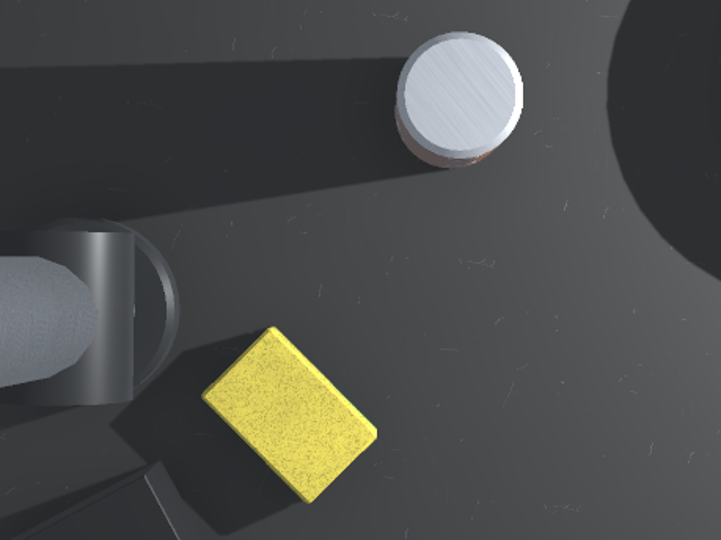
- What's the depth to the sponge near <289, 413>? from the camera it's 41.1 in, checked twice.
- No need to estimate: it's 41.1 in.
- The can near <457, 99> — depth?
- The depth is 37.3 in.
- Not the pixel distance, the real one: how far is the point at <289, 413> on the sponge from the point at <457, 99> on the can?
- It comes to 8.5 in.
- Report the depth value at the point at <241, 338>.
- Depth: 42.2 in.
